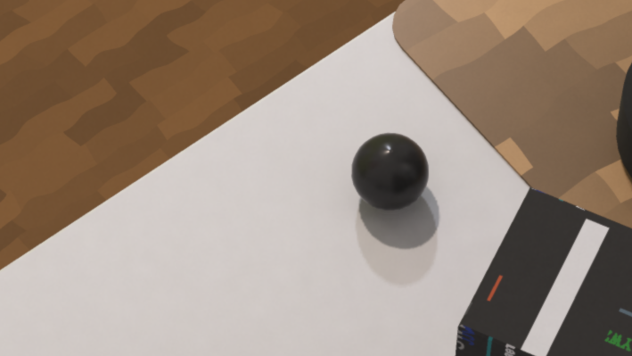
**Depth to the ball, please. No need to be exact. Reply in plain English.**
Relative to the camera, the ball sits at a depth of 1.01 m.

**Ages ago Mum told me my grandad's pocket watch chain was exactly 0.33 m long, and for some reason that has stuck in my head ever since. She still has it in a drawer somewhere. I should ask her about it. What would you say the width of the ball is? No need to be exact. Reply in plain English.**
The ball measures 0.03 m across.

